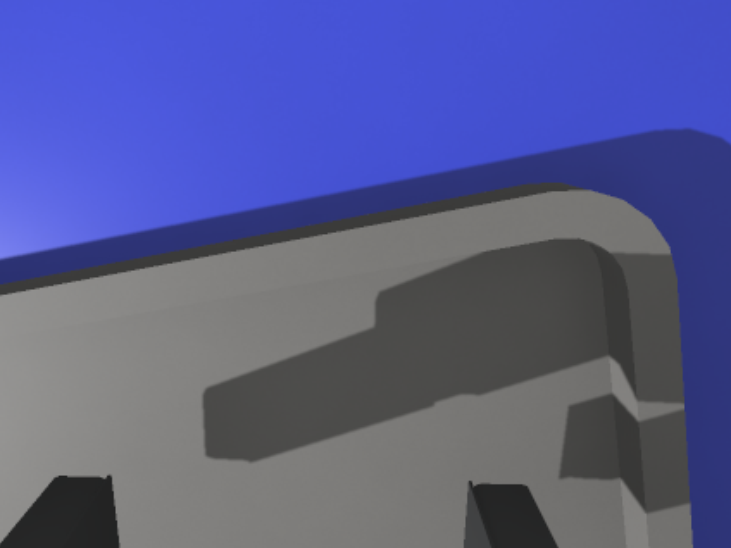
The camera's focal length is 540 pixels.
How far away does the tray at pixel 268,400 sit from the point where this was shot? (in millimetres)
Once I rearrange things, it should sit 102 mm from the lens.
113
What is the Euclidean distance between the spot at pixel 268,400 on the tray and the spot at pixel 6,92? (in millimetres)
79
